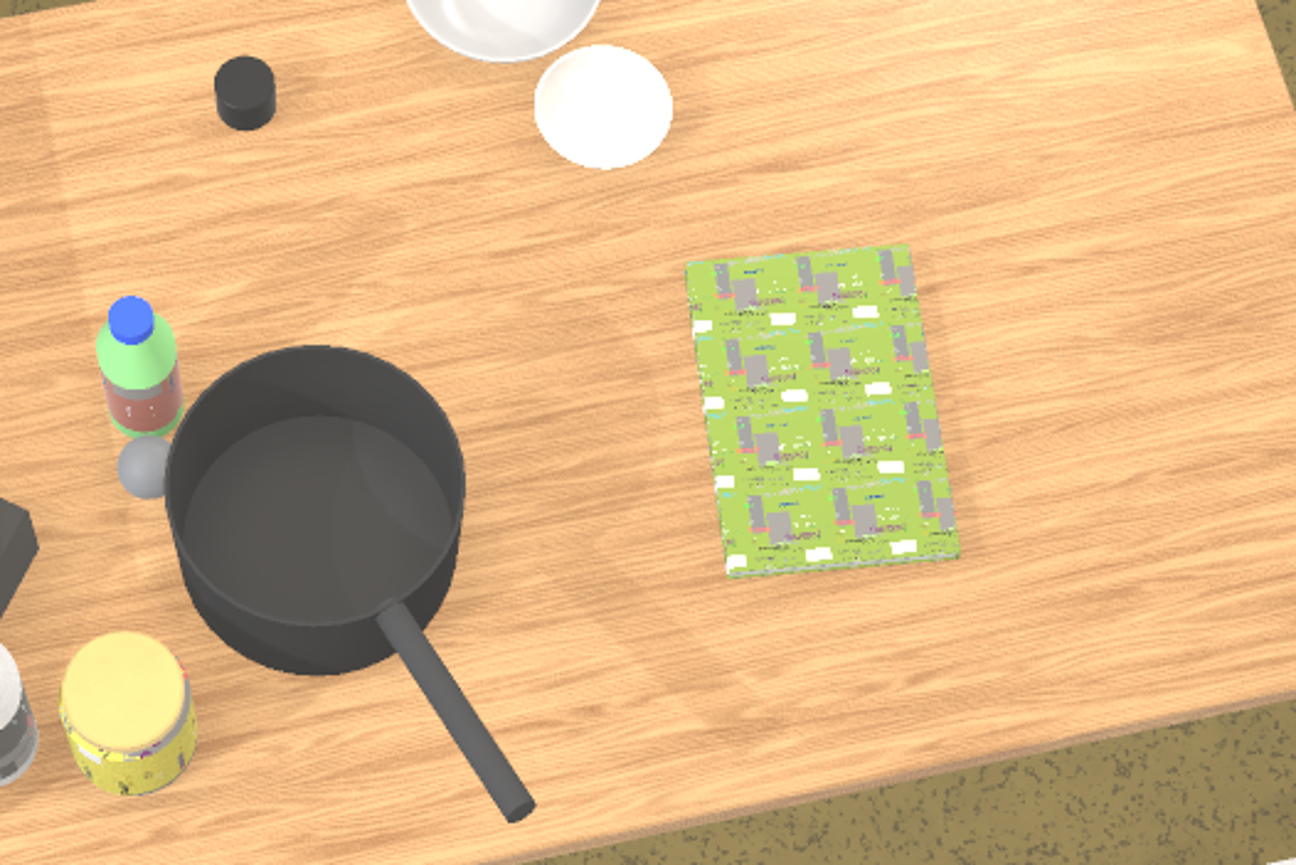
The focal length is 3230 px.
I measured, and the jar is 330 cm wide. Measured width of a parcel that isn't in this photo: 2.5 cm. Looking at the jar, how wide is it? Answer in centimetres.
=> That 330 cm doesn't fit this picture. I'd estimate 8 cm.
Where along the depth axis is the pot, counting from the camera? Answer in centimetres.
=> approximately 224 cm
